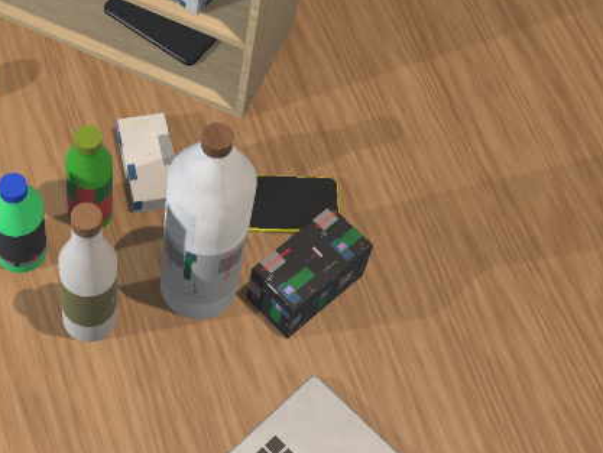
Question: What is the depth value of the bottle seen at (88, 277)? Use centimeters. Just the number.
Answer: 131

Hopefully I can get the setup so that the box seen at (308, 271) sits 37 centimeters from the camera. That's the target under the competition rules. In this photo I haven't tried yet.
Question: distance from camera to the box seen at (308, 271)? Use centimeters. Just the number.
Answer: 143

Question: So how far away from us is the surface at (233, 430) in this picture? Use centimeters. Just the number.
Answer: 141

